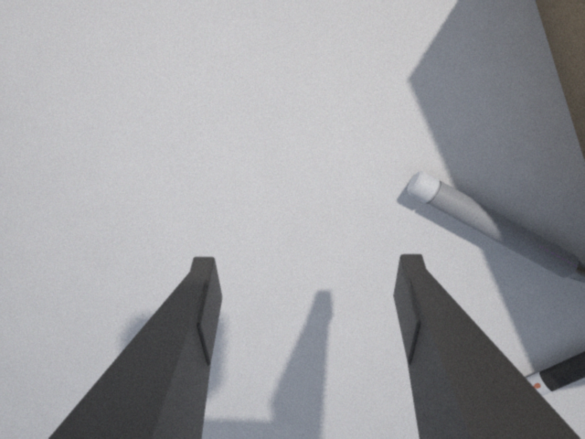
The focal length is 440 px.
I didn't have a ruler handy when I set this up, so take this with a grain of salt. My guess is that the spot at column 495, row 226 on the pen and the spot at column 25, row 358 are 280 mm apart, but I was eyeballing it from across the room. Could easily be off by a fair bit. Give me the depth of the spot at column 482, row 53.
The depth is 149 mm.
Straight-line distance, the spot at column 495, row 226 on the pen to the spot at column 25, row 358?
286 mm or so.
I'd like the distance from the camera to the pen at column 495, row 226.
Somewhere near 166 mm.
